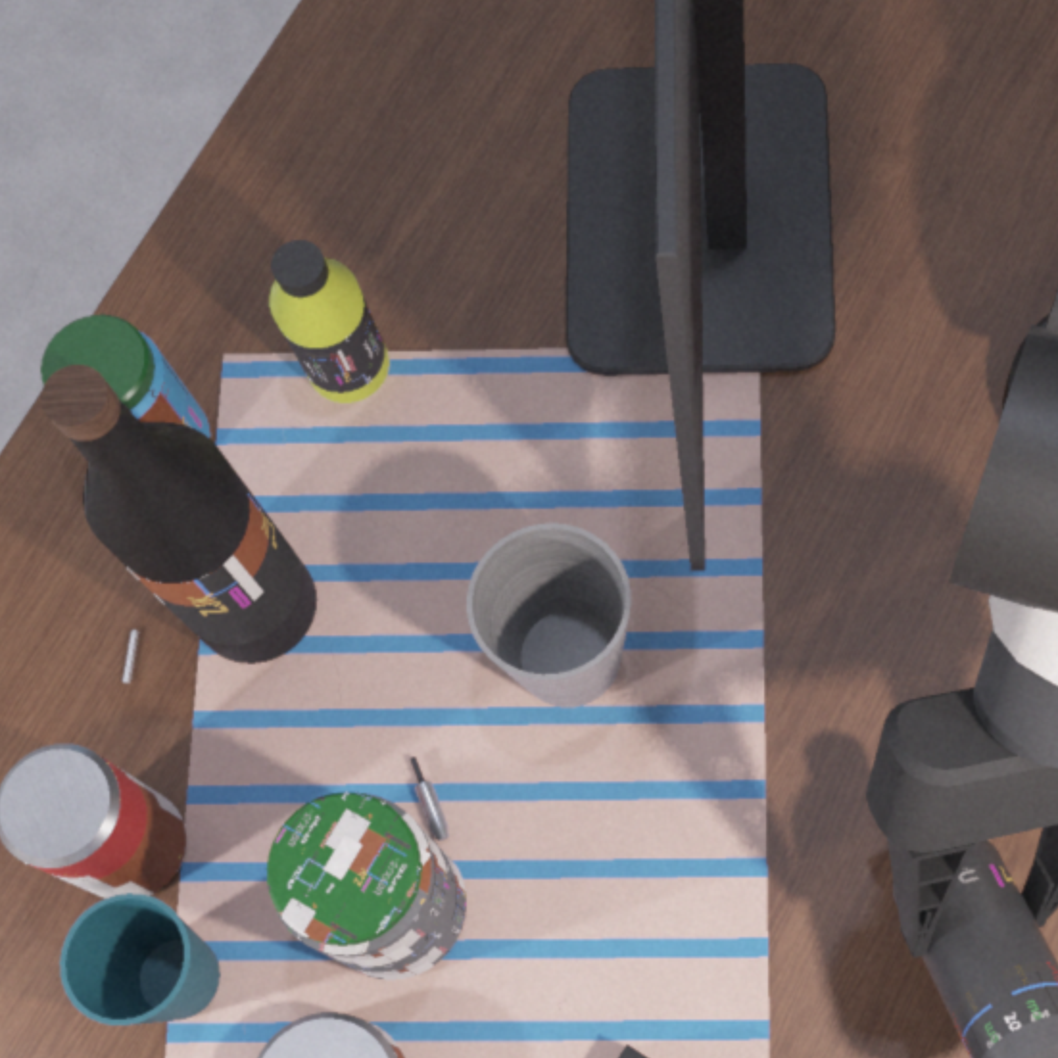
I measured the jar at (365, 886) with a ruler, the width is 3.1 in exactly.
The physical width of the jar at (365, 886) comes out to 3.1 in.
